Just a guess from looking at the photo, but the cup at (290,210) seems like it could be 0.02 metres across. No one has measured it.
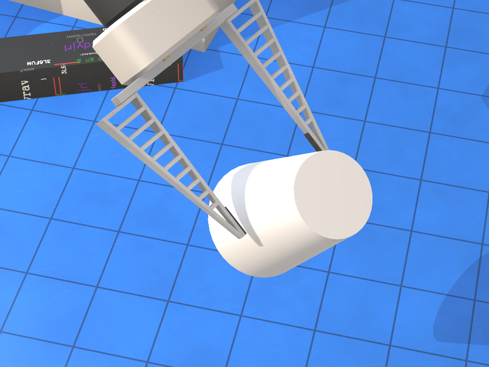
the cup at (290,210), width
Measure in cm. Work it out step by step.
Depth ≈ 79.7 cm
Endpoints: (266, 160), (313, 256)
Apparent size = sqrt((313 - 266)^2 + (256 - 160)^2) = 107 px
Focal length ≈ 1240 px
Real size = depth * apparent size / focal length = 79.7 * 107 / 1240 = 6.9 cm
